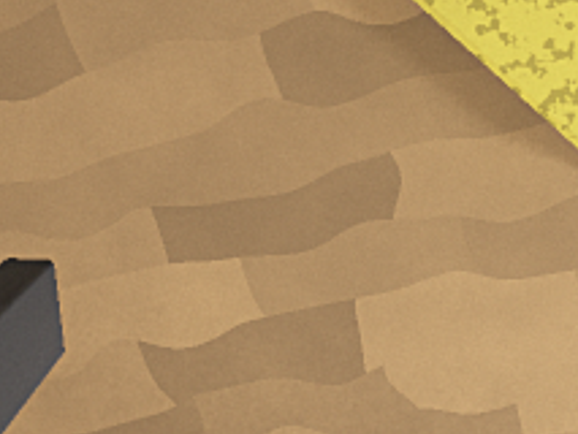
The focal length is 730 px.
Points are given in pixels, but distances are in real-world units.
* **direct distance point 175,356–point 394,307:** 75 mm
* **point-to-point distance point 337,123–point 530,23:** 71 mm
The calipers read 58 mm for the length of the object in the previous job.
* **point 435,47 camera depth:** 205 mm
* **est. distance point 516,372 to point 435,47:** 112 mm
